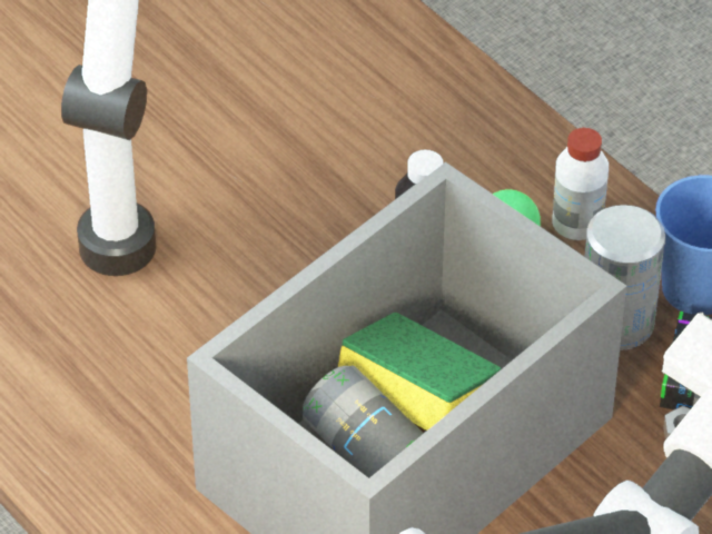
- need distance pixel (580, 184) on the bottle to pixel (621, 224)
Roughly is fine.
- Around 11 centimetres.
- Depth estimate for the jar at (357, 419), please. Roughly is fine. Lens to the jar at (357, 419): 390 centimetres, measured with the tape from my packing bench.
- 390 centimetres.
